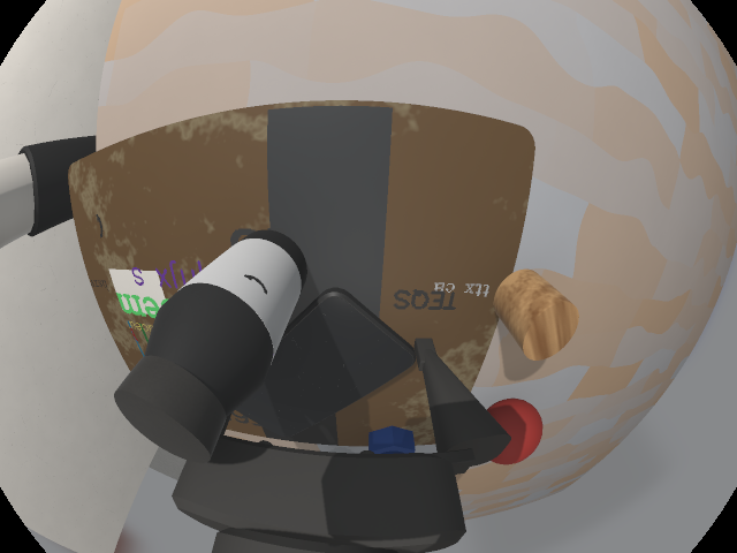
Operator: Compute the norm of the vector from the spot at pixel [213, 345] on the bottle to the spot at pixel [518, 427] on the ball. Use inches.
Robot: 7.6 in
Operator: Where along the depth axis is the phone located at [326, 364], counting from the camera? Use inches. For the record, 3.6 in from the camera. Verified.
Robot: 3.6 in
